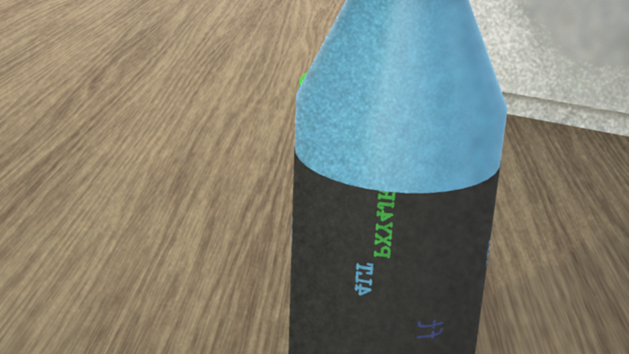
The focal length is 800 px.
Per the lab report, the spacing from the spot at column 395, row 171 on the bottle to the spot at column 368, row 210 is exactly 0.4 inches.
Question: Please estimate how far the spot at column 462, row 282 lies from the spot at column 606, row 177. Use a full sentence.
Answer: The vector from the spot at column 462, row 282 to the spot at column 606, row 177 has a length of 8 inches.

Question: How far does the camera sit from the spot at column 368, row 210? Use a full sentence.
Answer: The camera is separated from the spot at column 368, row 210 by 6.2 inches.

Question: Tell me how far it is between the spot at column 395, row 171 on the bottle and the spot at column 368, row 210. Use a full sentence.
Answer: Measured point to point, the spot at column 395, row 171 on the bottle and the spot at column 368, row 210 are 0.4 inches apart.

